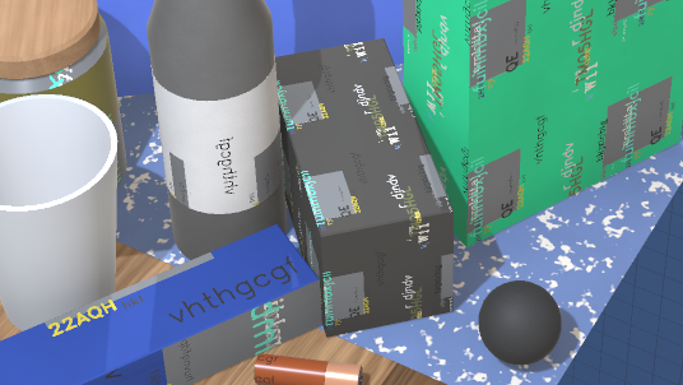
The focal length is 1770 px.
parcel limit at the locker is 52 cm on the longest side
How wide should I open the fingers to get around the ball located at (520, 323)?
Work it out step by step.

Distance from the camera ≈ 83.4 cm
Edges: (478, 322), (561, 322)
Size in pixels = 561 - 478 = 83 px
Actual size = distance from the camera × size in pixels / focal length = 83.4 × 83 / 1770 = 3.9 cm
